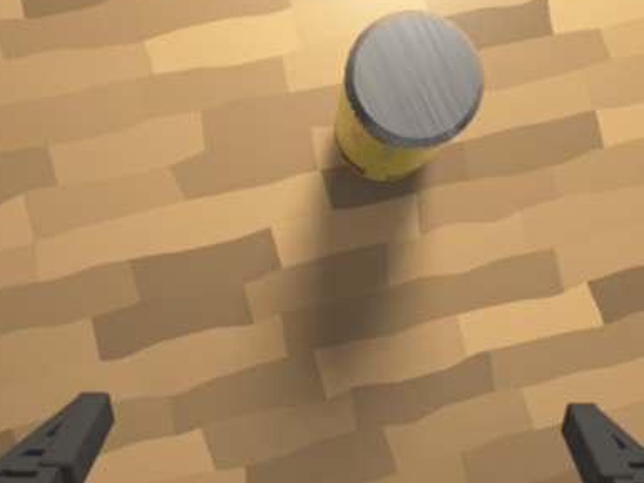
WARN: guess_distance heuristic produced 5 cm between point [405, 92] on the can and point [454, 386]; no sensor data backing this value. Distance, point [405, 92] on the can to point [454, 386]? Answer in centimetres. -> 20.8 cm
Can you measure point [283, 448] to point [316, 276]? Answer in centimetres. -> 11.2 cm
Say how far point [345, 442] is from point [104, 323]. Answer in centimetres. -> 17.2 cm
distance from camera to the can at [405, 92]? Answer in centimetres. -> 25.6 cm
